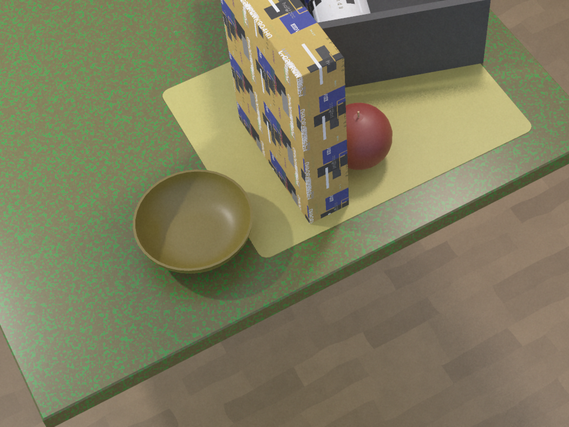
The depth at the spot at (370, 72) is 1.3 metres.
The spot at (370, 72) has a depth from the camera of 1.3 metres.
